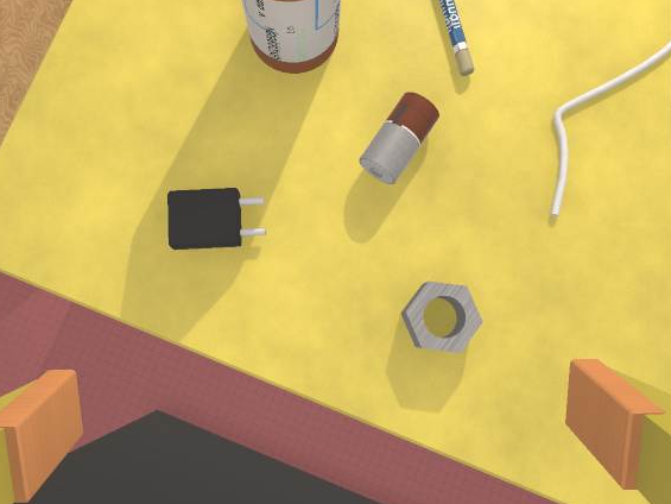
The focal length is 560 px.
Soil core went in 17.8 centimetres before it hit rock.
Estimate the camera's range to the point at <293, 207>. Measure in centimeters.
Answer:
34.7 centimetres
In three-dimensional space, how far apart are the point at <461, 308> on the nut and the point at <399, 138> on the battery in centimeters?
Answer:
10.5 centimetres
